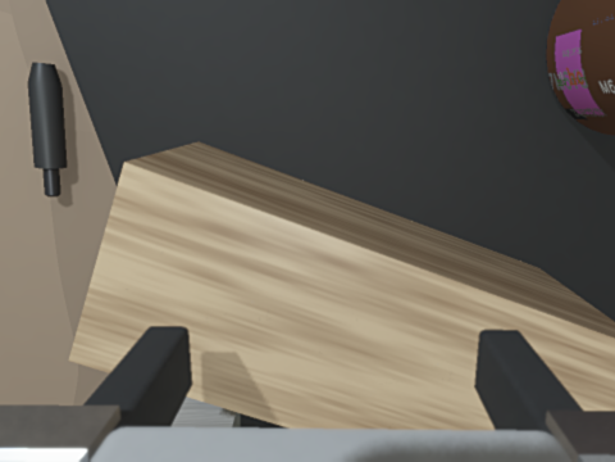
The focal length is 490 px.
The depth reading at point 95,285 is 4.9 inches.
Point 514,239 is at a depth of 7.8 inches.
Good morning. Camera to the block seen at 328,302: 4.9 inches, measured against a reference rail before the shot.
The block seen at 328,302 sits 4.9 inches from the camera.
